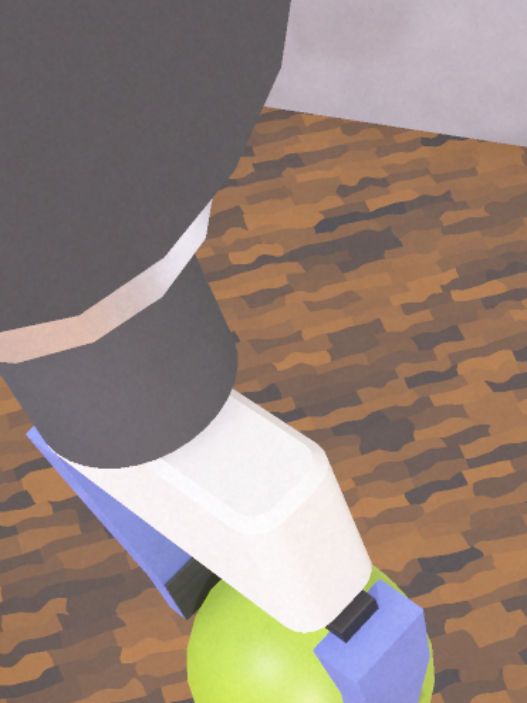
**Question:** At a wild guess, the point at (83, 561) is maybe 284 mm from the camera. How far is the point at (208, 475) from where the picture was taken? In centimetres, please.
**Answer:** 35.5

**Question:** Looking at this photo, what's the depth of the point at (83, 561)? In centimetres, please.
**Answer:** 179.5

